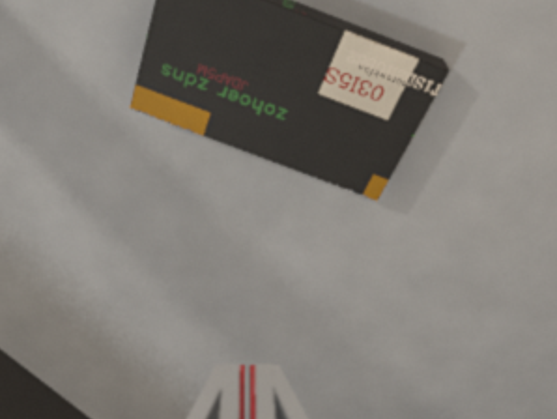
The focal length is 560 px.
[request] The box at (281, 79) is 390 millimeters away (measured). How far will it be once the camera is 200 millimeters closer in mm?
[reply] 190 millimeters.
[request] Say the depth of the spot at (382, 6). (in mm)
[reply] 385 millimeters.
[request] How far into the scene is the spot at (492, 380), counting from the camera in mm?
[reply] 563 millimeters.
